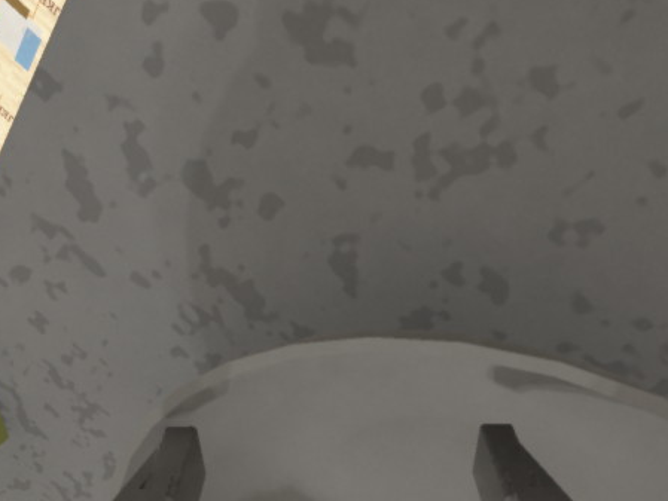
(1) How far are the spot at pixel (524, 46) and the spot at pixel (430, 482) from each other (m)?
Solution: Approx. 0.125 m.
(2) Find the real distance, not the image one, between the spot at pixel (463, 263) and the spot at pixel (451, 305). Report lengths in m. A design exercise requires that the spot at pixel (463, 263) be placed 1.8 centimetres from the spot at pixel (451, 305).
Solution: Approx. 0.013 m.
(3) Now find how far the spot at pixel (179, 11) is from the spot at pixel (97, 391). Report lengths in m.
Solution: Approx. 0.139 m.
